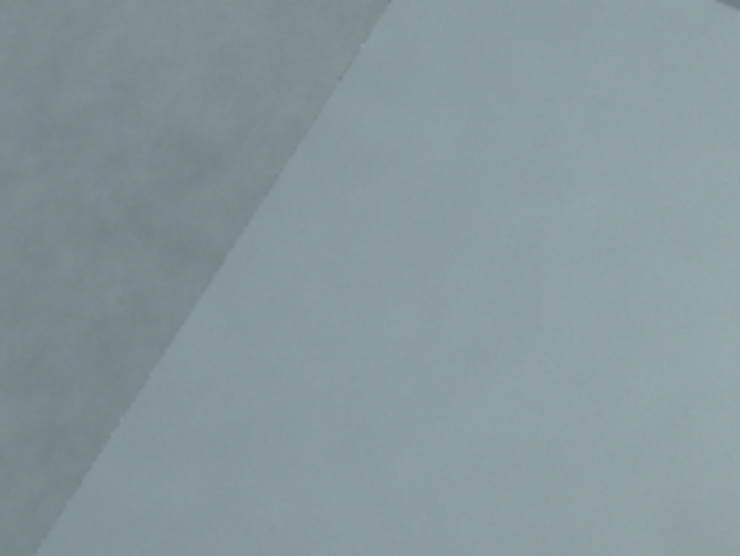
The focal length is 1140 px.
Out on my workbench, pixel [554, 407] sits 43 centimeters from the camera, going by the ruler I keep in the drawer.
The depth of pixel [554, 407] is 43 centimeters.
